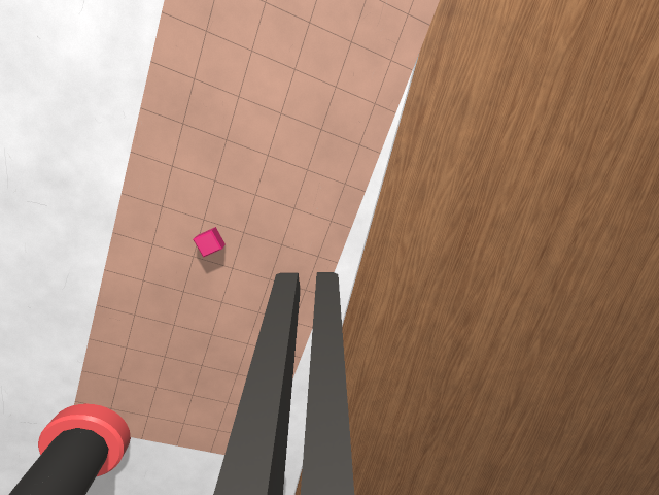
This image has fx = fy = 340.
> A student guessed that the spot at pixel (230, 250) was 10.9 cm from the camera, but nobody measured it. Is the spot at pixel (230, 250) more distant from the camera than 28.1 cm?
yes
